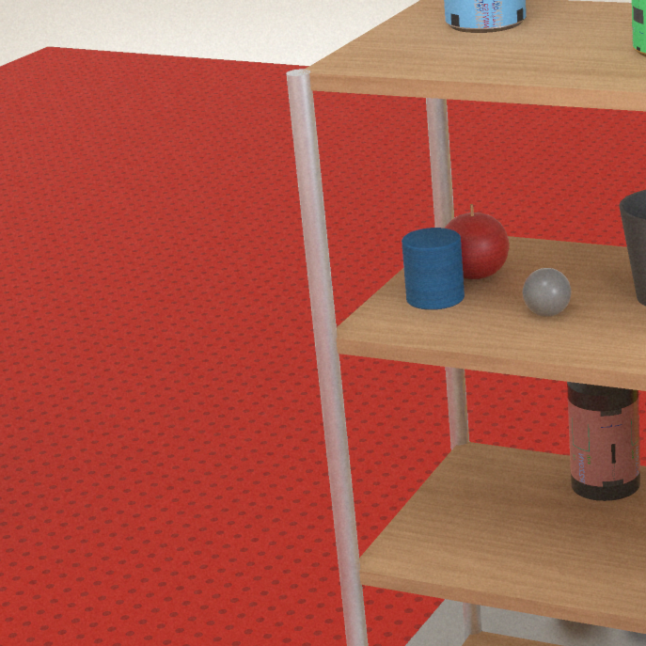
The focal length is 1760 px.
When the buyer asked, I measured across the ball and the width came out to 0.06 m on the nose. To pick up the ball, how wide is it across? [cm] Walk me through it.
True size ≈ 6.0 cm (from the question)
No estimate is needed, so the answer is 6.0 cm.
